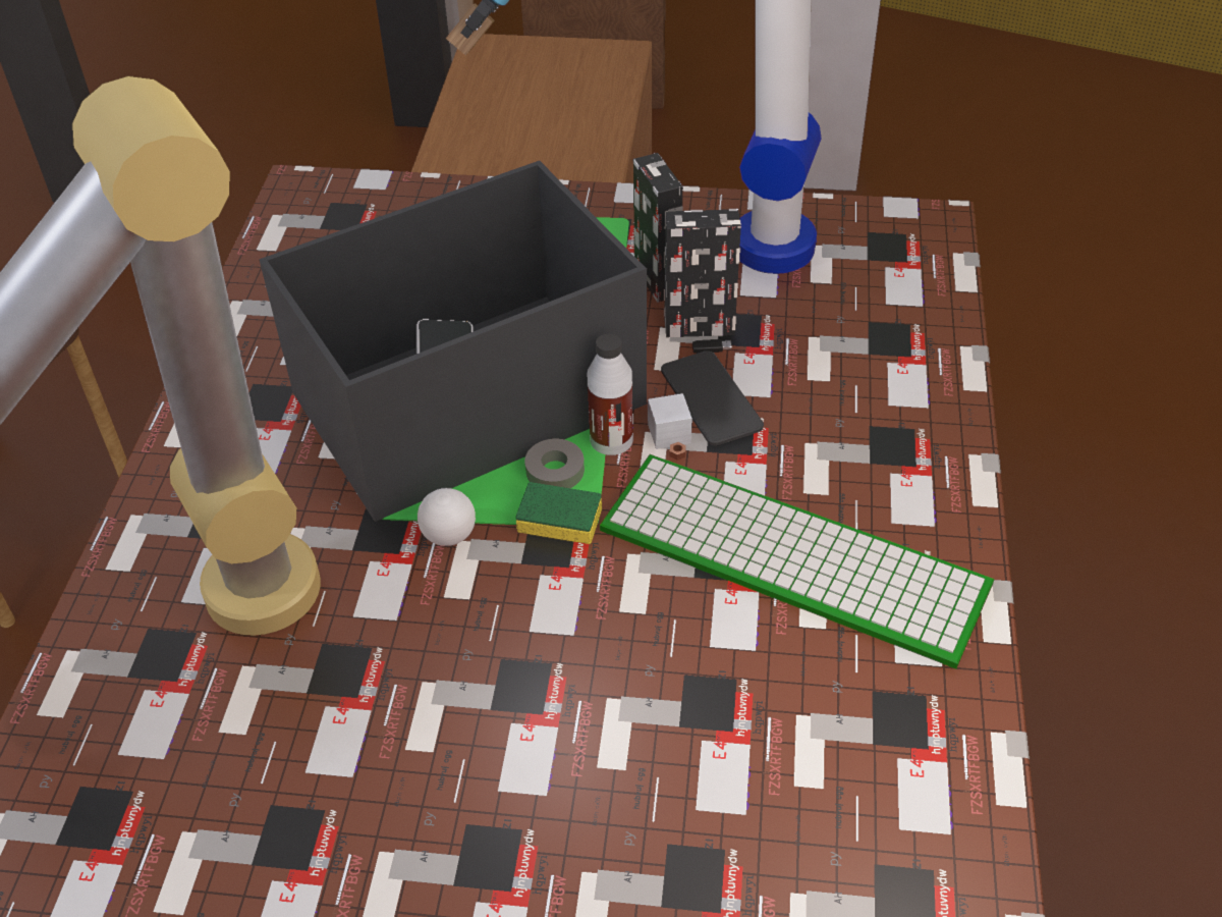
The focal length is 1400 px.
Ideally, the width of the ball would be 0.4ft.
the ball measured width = 0.2ft.
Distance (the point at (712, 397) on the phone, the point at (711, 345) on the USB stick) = 0.3ft.
